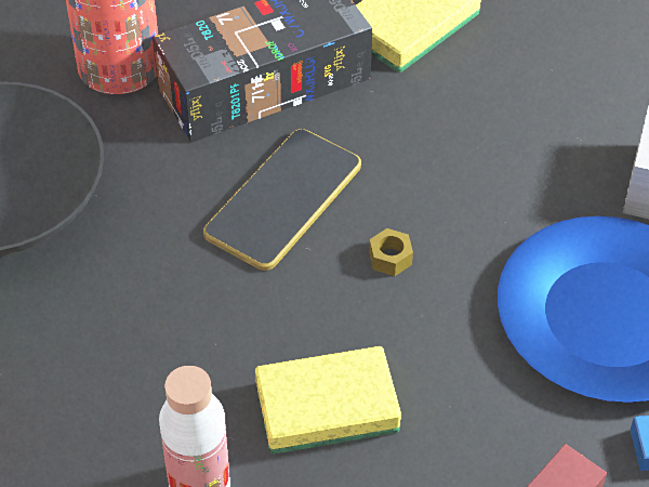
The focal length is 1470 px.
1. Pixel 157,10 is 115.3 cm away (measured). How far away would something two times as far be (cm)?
230.6
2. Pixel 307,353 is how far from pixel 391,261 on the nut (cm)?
8.6
